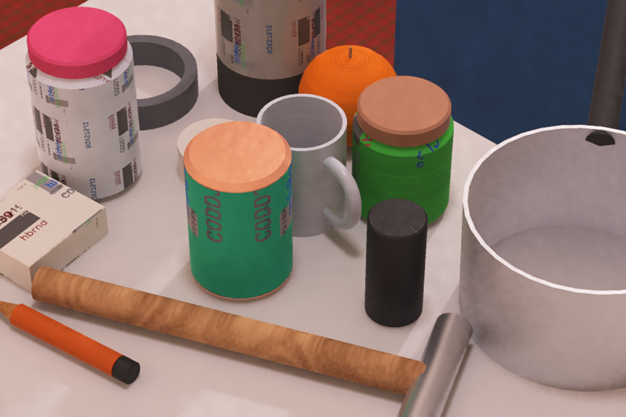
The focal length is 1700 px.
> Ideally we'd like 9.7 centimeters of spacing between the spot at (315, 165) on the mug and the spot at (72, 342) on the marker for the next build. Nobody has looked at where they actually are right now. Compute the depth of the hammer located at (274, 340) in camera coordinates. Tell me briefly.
Looks like 114.9 centimeters.
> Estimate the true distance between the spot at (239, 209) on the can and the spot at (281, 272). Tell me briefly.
roughly 7.9 centimeters
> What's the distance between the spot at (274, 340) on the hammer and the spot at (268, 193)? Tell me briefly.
Roughly 10 centimeters.
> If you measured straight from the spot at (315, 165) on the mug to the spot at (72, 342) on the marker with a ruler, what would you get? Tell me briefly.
Approximately 21.3 centimeters.
